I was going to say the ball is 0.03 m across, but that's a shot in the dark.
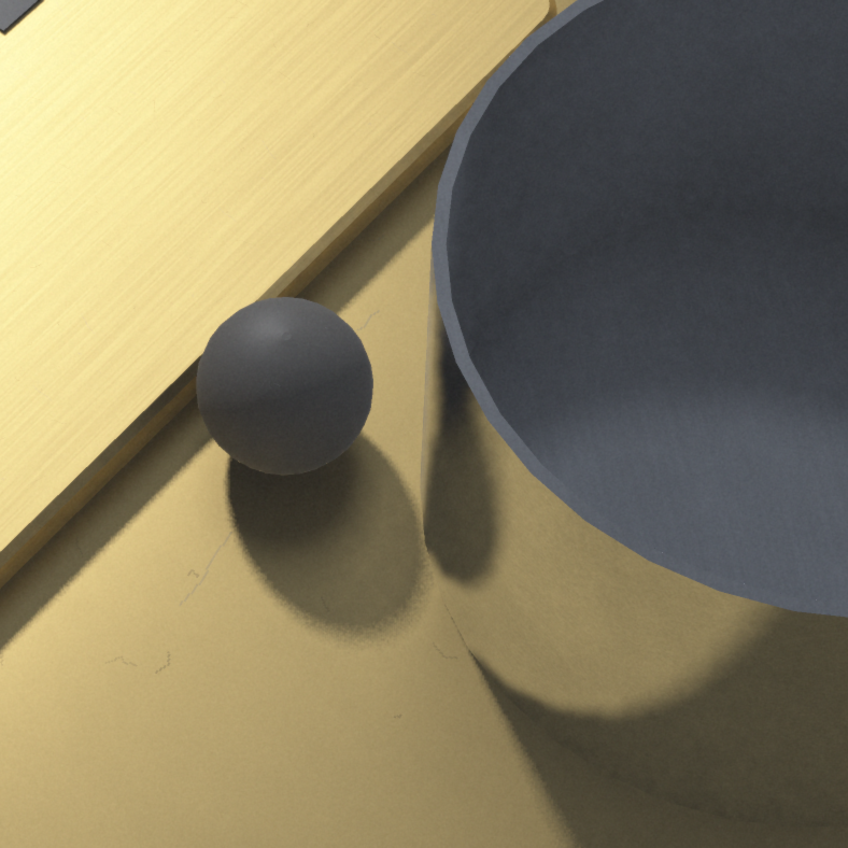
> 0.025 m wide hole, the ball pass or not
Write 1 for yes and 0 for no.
0
